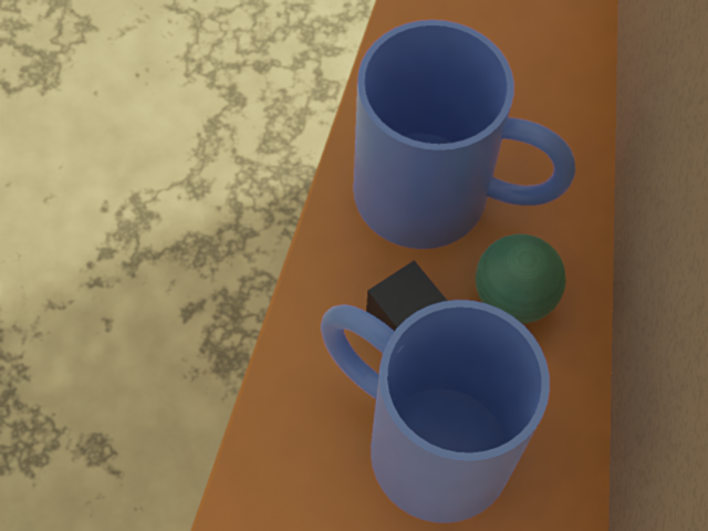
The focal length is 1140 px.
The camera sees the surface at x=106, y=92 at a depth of 63.5 in.
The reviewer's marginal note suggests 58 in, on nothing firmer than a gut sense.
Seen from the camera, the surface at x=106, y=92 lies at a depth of 63.5 in.
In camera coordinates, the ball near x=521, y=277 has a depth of 20.5 in.
